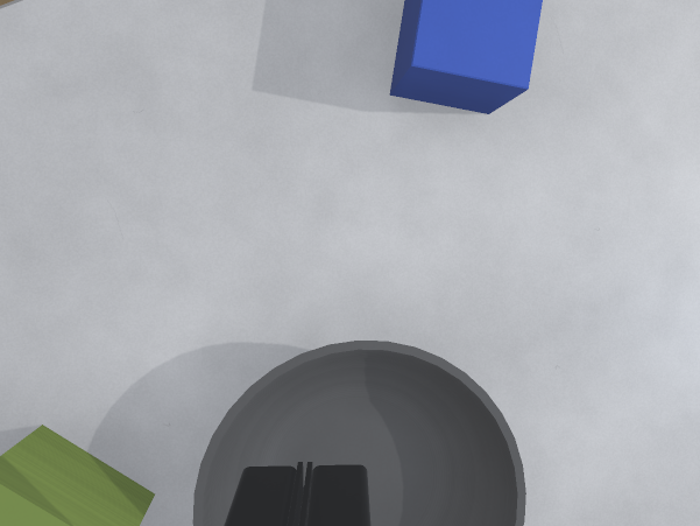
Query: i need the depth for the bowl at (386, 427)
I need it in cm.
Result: 23.2 cm
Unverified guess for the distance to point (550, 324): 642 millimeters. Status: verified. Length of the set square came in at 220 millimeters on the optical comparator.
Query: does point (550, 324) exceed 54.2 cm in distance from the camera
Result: no
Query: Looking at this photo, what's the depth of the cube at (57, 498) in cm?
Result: 18.7 cm
